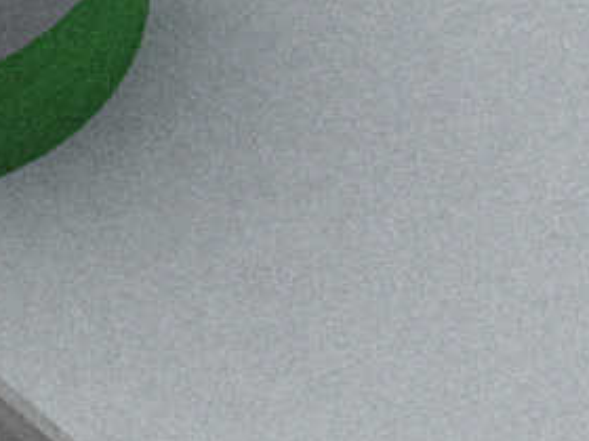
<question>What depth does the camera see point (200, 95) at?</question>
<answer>Around 24.7 cm</answer>
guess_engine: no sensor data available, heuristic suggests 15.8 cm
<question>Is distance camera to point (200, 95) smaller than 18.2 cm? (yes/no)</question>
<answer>No</answer>
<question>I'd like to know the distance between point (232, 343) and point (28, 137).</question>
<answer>Around 2.7 cm</answer>
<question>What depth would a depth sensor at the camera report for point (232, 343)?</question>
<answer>Around 23.1 cm</answer>
